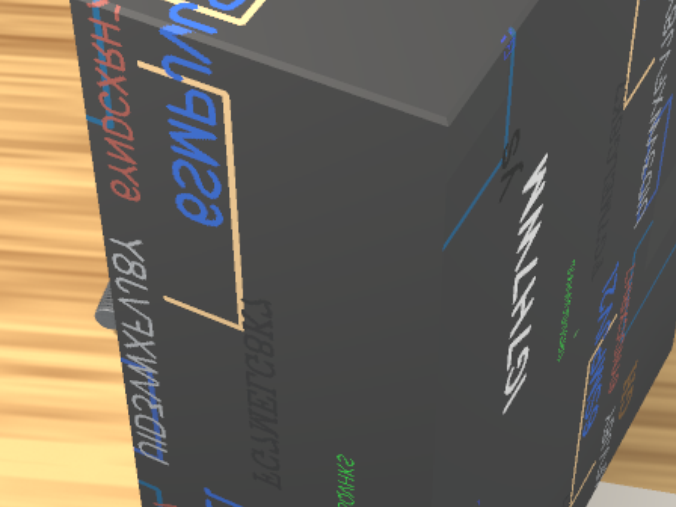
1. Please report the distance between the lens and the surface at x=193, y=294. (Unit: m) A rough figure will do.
Roughly 0.32m.
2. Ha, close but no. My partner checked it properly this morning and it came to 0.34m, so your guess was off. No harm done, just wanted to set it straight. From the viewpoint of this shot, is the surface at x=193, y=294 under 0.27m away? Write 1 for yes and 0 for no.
0
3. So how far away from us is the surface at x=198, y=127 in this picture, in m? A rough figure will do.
That's 0.31m.
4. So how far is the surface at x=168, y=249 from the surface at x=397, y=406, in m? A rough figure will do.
Straight line: 0.05m.
